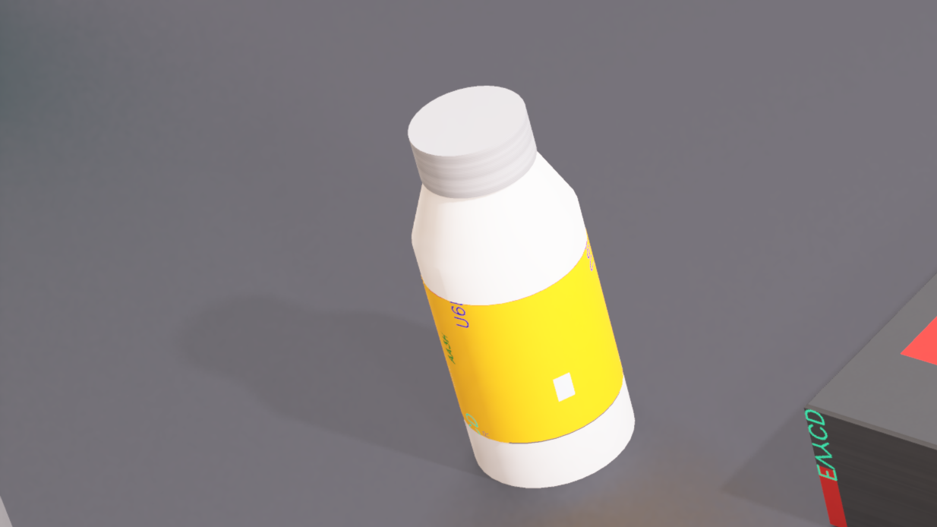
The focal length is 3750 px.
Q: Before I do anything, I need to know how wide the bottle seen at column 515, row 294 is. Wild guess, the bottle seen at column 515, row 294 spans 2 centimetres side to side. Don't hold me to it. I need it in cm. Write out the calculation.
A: Depth ≈ 95.0 cm
Edge pixels: (431, 309), (594, 263)
Size in the image = √((594 - 431)² + (309 - 263)²) = 169 px
Real size = depth · size in the image / focal length = 95.0 · 169 / 3750 = 4.3 cm
